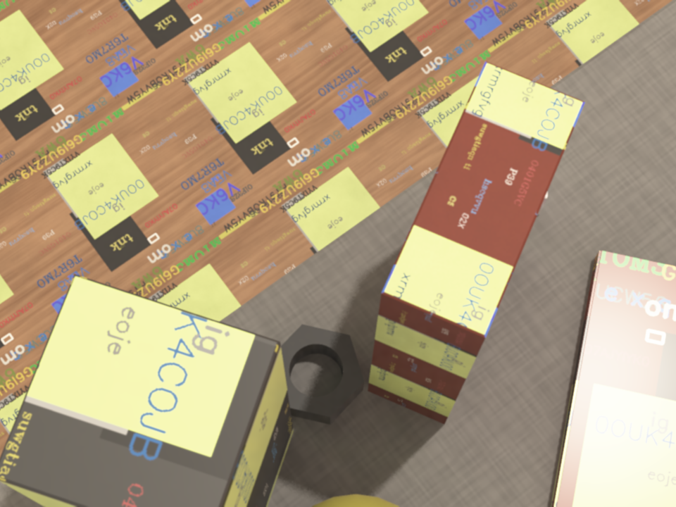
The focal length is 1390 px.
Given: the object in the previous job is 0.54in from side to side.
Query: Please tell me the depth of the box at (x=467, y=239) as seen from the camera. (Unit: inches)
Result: 18.9in.
